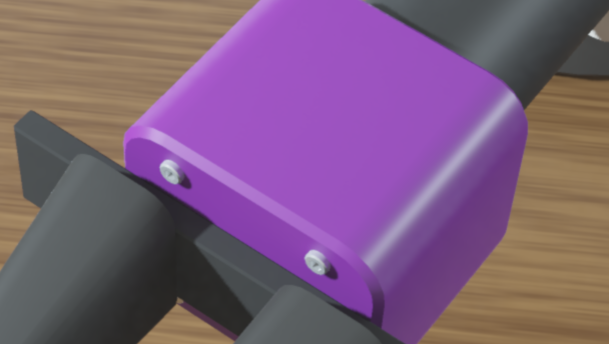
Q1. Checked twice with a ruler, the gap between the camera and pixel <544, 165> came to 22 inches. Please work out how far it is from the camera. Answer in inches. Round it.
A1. The z-distance from the camera to pixel <544, 165> is 22 inches.

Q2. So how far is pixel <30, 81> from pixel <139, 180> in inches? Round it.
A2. From pixel <30, 81> to pixel <139, 180> it is 9 inches.

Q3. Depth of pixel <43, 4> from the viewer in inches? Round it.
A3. Seen from the camera, pixel <43, 4> lies at a depth of 24 inches.

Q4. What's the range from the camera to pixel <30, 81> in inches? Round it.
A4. Relative to the camera, pixel <30, 81> sits at a depth of 23 inches.

